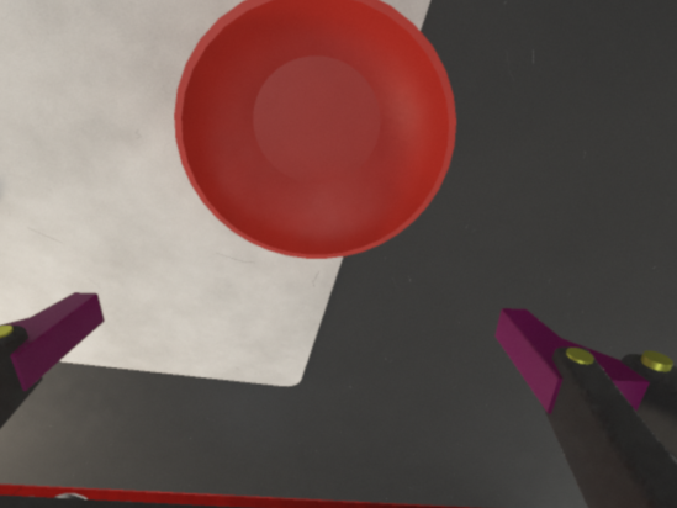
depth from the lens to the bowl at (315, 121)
187 mm.
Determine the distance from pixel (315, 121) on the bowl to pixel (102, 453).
496 mm.
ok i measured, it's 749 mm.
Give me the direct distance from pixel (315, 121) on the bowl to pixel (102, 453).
749 mm.
